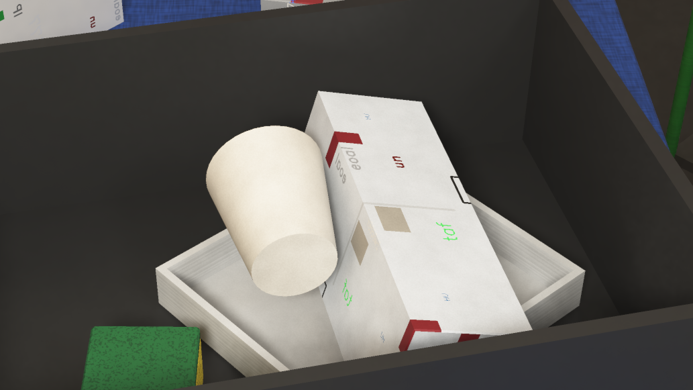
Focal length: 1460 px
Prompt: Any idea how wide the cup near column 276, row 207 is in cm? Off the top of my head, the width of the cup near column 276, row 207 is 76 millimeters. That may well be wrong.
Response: 5.9 centimeters.

